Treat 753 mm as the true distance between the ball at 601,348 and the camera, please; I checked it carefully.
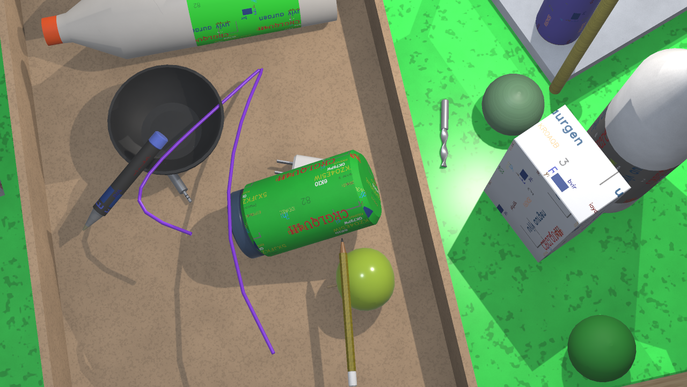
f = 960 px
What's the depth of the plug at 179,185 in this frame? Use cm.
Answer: Roughly 82.6 centimeters.
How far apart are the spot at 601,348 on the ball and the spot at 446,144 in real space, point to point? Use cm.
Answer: Roughly 22.3 centimeters.
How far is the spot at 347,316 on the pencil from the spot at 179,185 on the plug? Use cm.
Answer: Roughly 19.1 centimeters.
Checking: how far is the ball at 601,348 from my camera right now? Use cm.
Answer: 75.3 centimeters.
